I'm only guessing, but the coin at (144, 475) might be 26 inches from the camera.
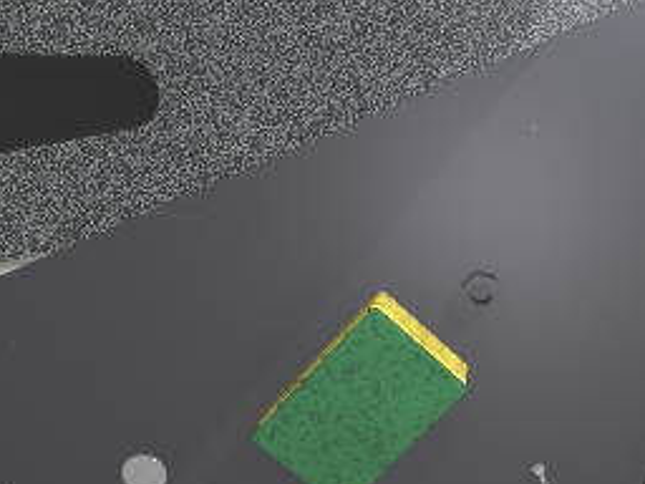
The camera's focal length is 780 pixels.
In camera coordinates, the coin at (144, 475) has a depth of 16 inches.
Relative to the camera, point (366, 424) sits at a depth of 14 inches.
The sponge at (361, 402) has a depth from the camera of 14 inches.
